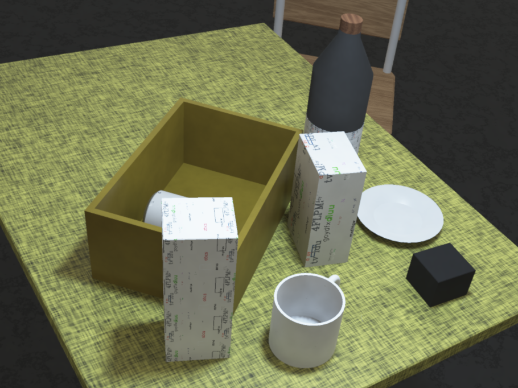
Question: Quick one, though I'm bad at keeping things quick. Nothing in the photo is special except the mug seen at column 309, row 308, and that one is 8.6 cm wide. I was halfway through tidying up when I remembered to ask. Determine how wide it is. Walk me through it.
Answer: Actual size = 8.6 cm (given)
Answer: 8.6 cm
